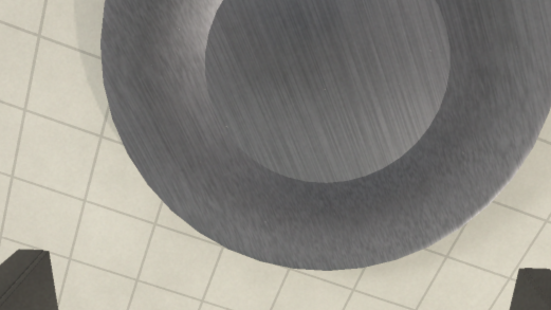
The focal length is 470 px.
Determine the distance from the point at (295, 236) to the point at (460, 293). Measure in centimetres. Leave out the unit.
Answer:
10.3
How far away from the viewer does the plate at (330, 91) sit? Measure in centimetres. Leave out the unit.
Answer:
22
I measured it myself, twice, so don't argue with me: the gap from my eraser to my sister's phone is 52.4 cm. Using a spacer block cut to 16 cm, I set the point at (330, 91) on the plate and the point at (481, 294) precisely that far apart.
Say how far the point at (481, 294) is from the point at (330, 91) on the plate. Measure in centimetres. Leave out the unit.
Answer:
16
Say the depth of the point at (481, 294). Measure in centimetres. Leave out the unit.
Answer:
28.8
